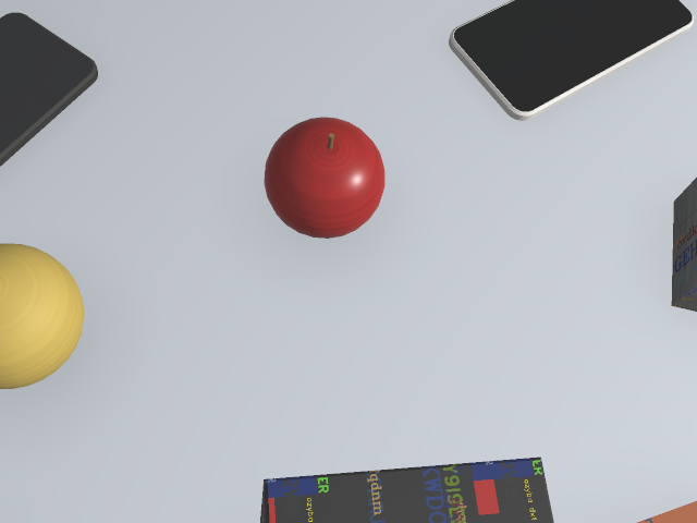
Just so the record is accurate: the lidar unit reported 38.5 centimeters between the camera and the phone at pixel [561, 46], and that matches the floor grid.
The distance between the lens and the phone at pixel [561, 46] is 38.5 centimeters.
